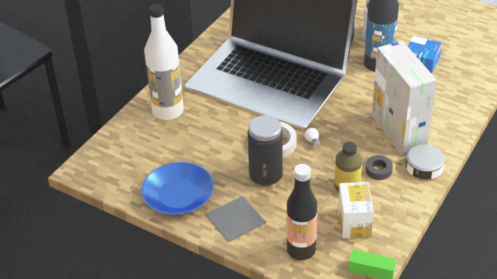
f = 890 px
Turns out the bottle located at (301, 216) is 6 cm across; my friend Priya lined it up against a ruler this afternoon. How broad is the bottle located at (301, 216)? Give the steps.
Physical size ≈ 6.0 cm (given)
There's nothing to calculate: the width is 6.0 cm.
